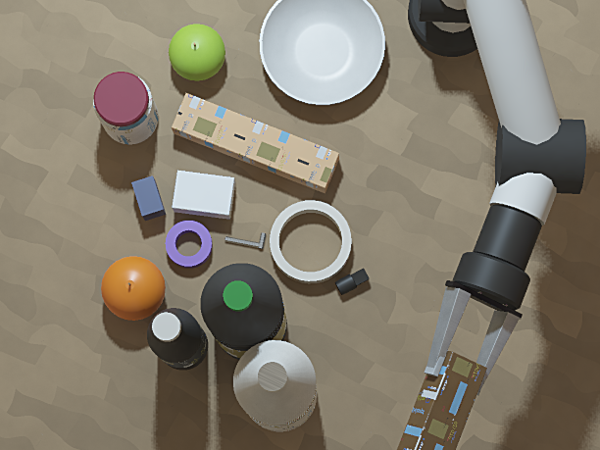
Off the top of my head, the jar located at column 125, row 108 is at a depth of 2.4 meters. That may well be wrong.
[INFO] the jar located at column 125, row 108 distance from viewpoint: 2.03 meters
